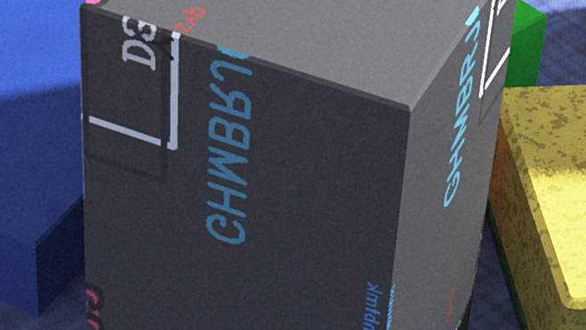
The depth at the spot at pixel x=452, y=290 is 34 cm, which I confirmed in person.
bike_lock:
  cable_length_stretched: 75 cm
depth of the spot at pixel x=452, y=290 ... 34 cm.
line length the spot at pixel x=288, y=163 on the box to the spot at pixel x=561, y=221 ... 8 cm.
